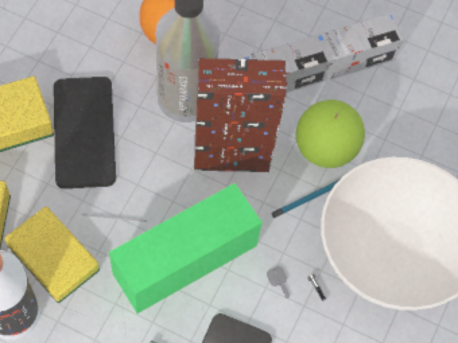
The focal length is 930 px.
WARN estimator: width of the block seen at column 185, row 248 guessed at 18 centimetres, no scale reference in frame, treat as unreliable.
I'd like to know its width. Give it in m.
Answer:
0.076 m
